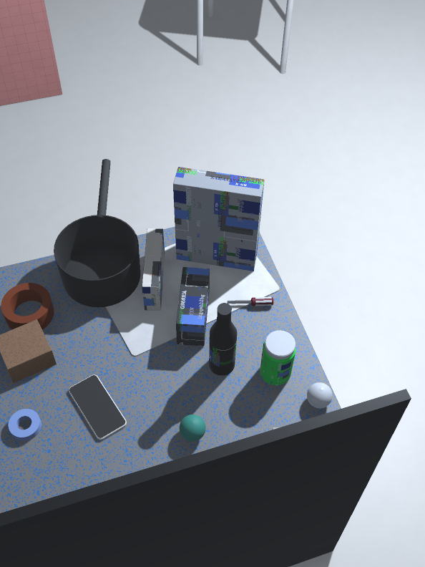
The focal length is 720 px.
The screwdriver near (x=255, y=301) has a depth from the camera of 1.75 m.
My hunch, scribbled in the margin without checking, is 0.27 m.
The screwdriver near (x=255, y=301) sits 1.75 m from the camera.
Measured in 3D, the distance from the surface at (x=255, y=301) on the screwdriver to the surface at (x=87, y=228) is 0.46 m.
